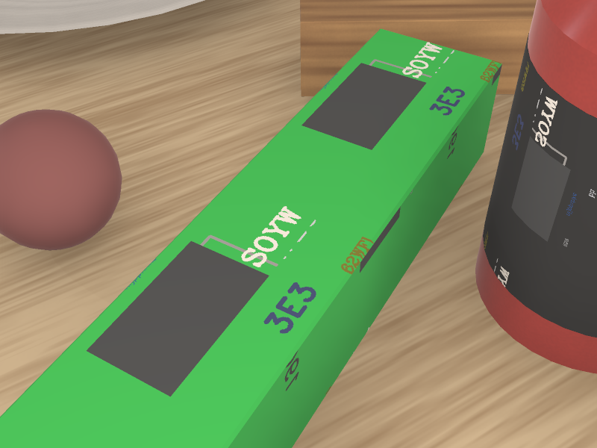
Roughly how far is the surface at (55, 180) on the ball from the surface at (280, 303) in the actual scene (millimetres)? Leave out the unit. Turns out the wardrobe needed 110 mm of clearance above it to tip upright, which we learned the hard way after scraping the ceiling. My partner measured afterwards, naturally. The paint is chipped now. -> 80
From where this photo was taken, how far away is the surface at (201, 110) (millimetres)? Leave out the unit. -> 290
